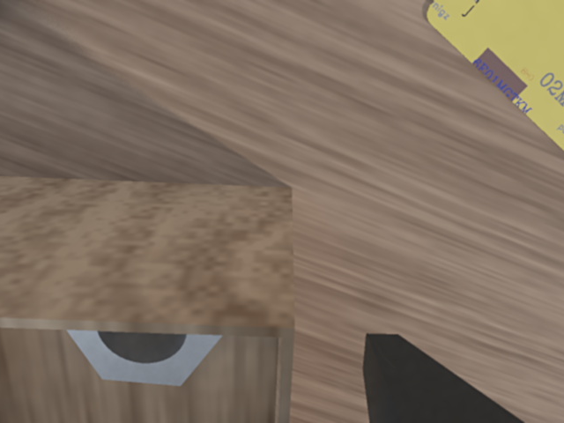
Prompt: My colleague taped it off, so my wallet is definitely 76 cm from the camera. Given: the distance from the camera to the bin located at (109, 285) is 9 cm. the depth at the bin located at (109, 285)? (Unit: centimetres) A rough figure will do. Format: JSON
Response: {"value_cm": 9}

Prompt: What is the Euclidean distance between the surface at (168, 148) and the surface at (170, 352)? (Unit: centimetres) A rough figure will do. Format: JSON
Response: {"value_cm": 5}

